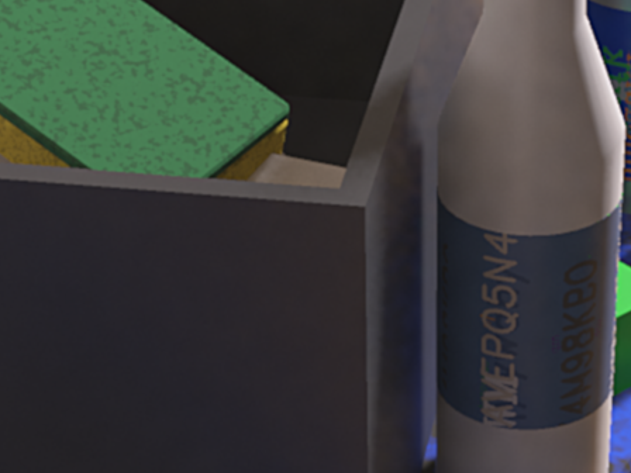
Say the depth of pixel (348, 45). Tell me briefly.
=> The camera is separated from pixel (348, 45) by 45 inches.
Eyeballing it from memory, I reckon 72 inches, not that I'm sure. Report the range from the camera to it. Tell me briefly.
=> Pixel (348, 45) is at a depth of 45 inches.
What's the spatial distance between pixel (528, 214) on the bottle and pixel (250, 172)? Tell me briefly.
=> The 3D distance between pixel (528, 214) on the bottle and pixel (250, 172) comes to 4.3 inches.
